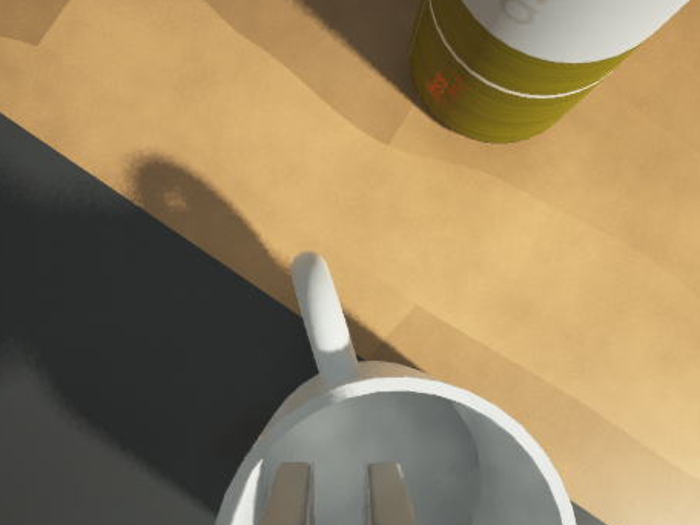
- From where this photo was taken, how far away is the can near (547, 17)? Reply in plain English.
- The range from the camera to the can near (547, 17) is 13.5cm.
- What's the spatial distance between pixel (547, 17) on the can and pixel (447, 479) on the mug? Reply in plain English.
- From pixel (547, 17) on the can to pixel (447, 479) on the mug it is 14.7cm.
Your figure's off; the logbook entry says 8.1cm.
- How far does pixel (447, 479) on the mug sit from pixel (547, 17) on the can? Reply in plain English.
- From pixel (547, 17) on the can to pixel (447, 479) on the mug it is 8.1cm.
